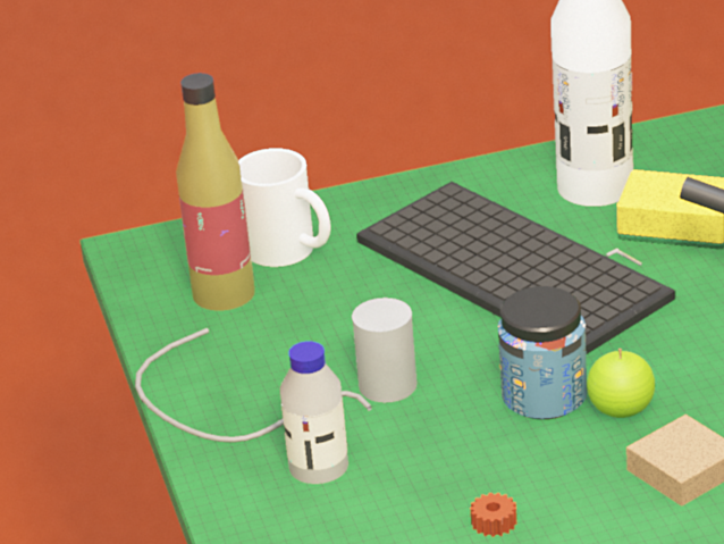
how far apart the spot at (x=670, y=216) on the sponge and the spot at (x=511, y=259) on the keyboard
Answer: They're about 0.16 m apart.
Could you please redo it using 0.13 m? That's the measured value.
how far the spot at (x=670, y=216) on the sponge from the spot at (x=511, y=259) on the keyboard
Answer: No need to estimate: it's 0.13 m.
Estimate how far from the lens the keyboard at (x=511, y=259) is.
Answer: It's 2.03 m away.
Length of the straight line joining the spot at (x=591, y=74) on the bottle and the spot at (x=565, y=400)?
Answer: 0.31 m
